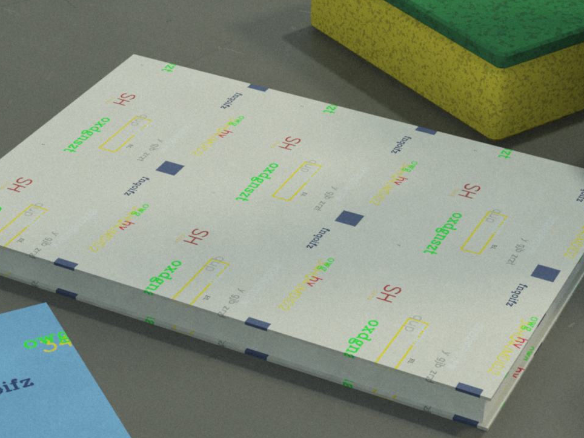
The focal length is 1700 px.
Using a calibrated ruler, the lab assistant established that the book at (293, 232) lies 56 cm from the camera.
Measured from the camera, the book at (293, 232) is 56 cm away.
